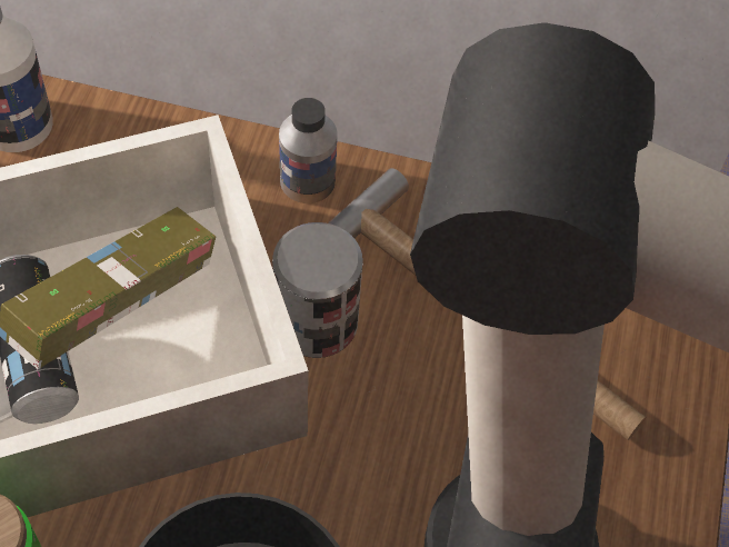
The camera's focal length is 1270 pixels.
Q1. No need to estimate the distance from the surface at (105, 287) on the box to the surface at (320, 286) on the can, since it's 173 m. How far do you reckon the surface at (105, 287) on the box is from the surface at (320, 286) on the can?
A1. About 173mm, going by the photo. Is 173 m a typo?

